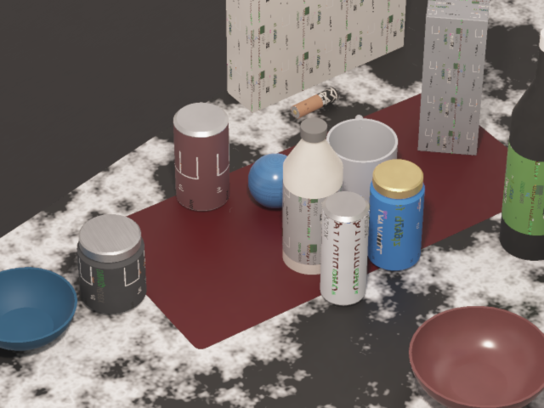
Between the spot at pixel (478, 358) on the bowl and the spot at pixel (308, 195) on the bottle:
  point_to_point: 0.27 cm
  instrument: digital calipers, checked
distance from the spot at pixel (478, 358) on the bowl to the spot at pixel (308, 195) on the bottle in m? That 0.27 cm doesn't fit this picture. I'd estimate 0.27 m.
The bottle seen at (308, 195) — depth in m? 2.27 m
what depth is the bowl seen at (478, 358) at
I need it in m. 2.23 m
